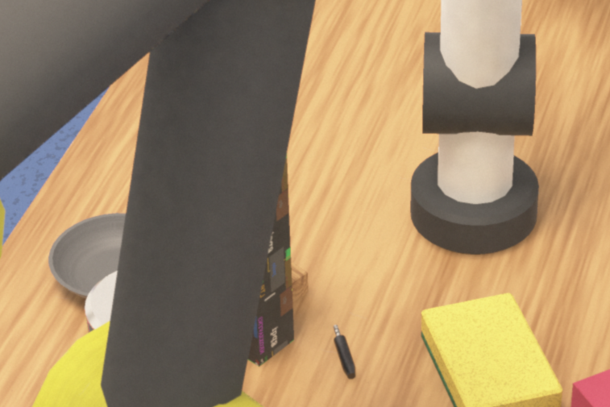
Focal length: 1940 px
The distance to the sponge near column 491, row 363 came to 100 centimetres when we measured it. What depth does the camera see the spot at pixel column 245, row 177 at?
The camera is 75 centimetres from the spot at pixel column 245, row 177.
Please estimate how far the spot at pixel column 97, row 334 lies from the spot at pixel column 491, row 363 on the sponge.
Straight line: 24 centimetres.
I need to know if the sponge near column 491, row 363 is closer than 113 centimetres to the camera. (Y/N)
Y
